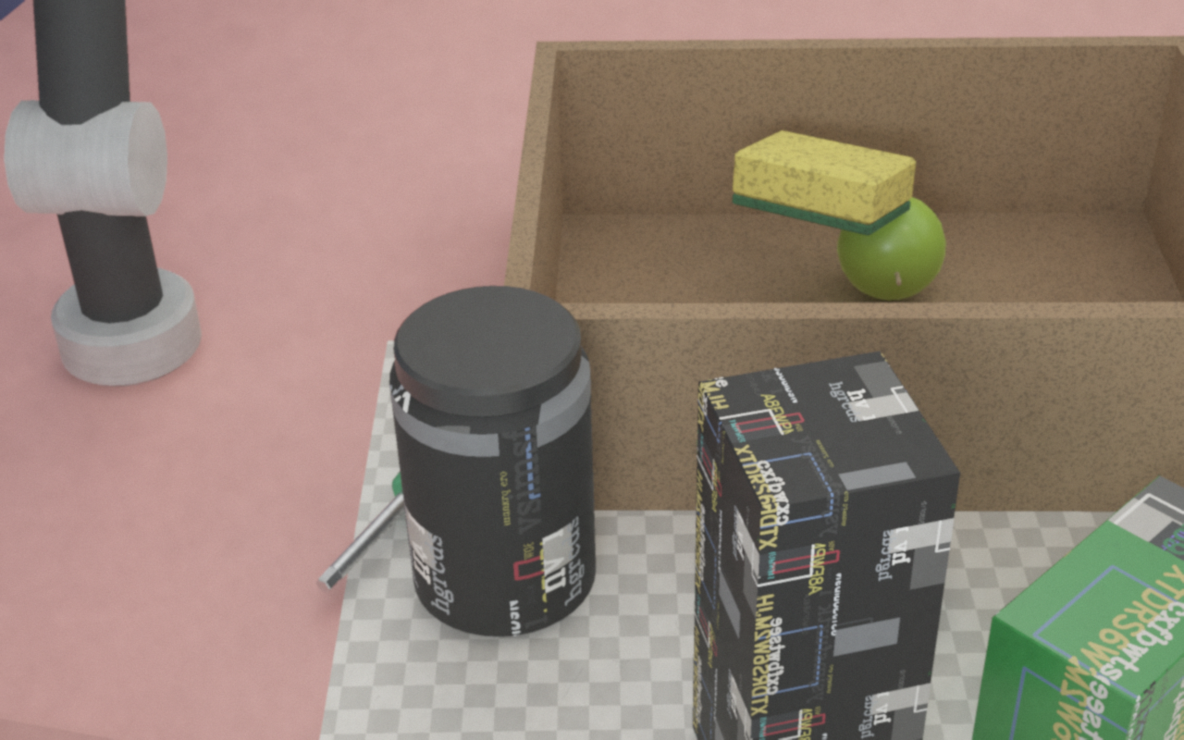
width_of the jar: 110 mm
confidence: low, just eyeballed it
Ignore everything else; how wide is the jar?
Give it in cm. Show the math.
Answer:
Depth ≈ 74.3 cm
Endpoints: (398, 465), (592, 456)
Size in the image = √((592 - 398)² + (465 - 456)²) = 194 px
Focal length ≈ 1660 px
True size = depth · size in the image / focal length = 74.3 · 194 / 1660 = 8.7 cm
